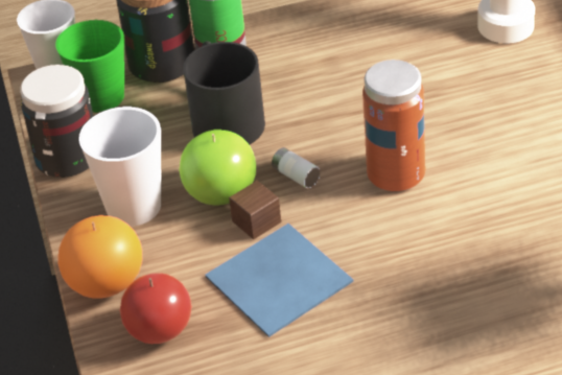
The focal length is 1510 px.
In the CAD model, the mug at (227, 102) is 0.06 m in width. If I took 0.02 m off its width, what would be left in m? 0.04
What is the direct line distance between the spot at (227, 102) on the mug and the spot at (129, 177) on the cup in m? 0.11
